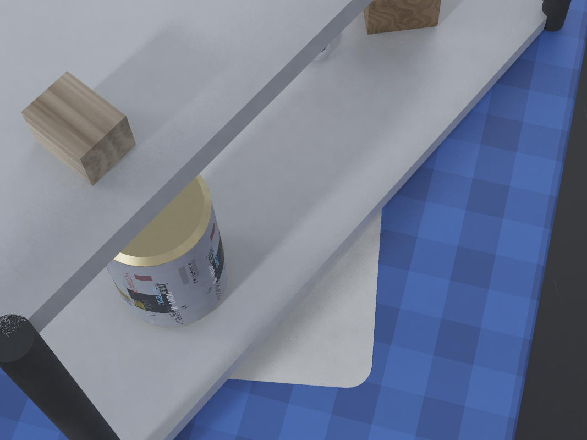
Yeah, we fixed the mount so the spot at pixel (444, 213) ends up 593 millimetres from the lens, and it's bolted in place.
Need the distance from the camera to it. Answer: 593 millimetres
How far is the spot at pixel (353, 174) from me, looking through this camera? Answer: 591 millimetres
